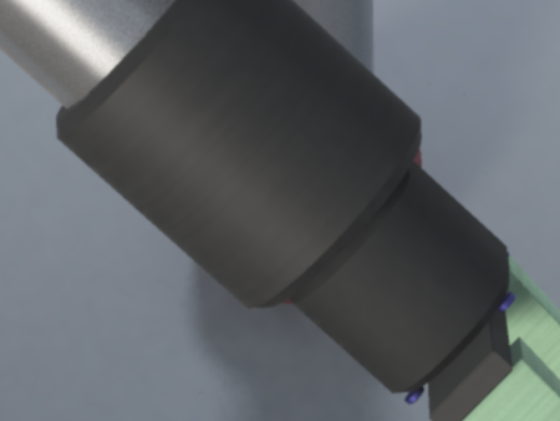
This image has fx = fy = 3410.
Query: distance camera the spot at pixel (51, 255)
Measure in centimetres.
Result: 114.1 cm
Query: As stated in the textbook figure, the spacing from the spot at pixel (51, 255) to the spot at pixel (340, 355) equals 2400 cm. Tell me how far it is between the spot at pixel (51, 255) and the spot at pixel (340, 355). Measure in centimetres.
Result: 2400 cm can't be right. It looks like about 10.6 cm.
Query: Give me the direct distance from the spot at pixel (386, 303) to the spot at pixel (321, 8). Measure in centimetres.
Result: 32.4 cm
